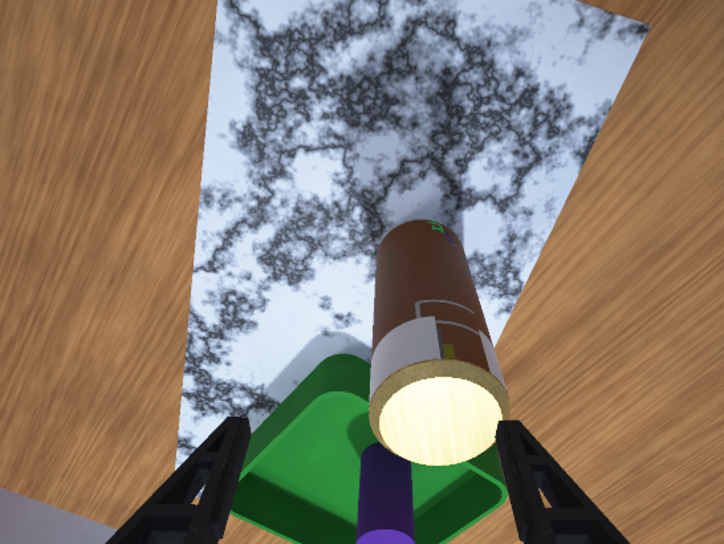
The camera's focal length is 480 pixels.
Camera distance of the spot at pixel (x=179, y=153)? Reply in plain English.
27 centimetres.
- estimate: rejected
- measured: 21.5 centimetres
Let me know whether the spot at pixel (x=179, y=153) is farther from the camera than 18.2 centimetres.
Yes
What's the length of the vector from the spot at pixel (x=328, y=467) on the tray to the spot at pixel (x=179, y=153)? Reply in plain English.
It comes to 20.6 centimetres.
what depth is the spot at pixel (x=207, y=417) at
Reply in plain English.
29.2 centimetres from the camera.
